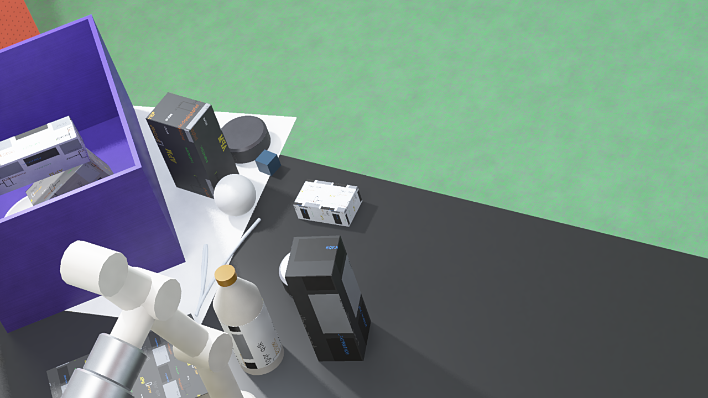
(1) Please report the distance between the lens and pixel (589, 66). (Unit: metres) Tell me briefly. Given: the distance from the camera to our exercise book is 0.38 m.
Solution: The depth of pixel (589, 66) is 3.97 m.
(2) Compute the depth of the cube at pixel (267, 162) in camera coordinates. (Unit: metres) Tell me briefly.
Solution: The distance between the lens and the cube at pixel (267, 162) is 2.72 m.
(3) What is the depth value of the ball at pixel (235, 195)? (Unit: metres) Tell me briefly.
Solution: The z-distance from the camera to the ball at pixel (235, 195) is 2.64 m.
